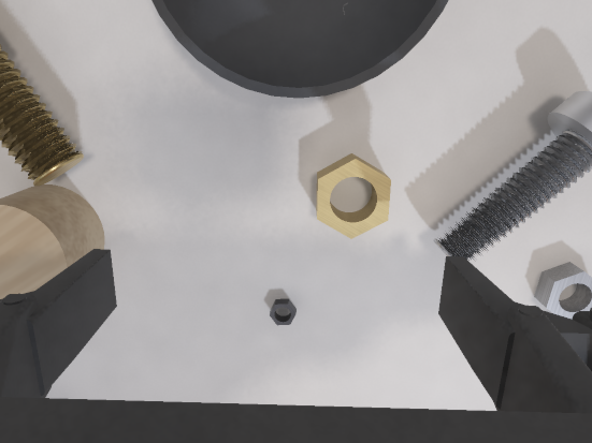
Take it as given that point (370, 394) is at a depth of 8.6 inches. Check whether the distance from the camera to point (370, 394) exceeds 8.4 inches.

yep

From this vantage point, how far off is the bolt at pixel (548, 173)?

around 6.5 inches

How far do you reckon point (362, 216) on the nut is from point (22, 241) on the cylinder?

around 5 inches

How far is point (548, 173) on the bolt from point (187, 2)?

around 5.4 inches

